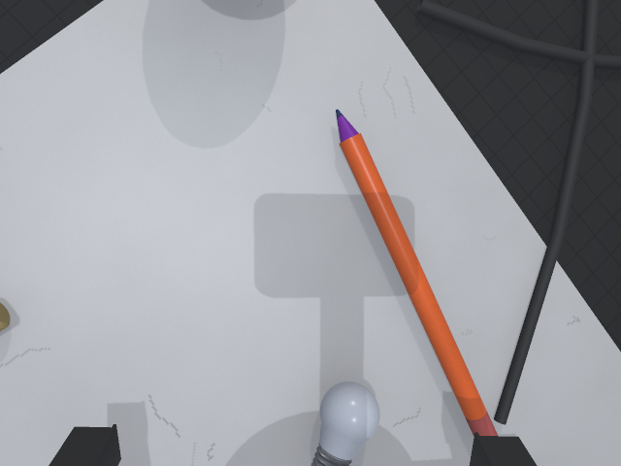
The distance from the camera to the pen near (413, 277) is 0.151 metres.
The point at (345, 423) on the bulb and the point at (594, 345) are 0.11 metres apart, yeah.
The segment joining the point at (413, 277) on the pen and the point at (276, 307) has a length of 0.049 metres.
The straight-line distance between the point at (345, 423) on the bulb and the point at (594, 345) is 0.11 metres.
